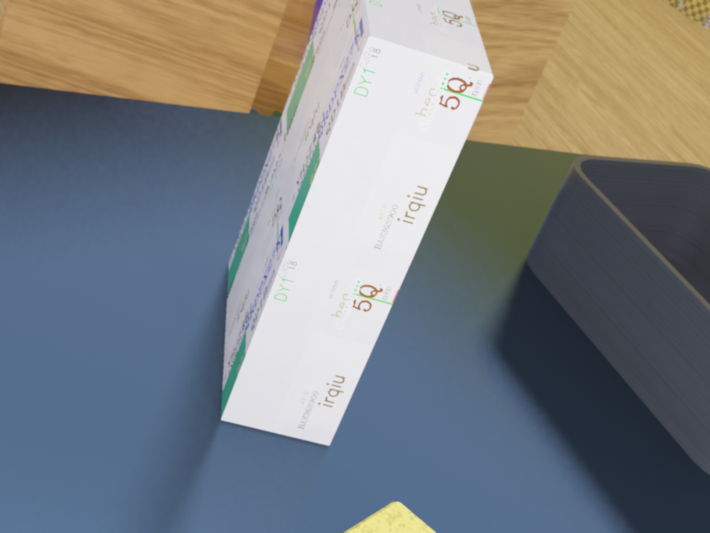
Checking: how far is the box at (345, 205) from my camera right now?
About 62.5 centimetres from the camera.
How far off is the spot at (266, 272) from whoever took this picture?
It's roughly 67.4 centimetres from the lens.
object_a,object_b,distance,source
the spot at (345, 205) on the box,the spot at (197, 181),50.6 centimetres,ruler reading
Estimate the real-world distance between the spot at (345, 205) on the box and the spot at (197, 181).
I get 50.6 centimetres.
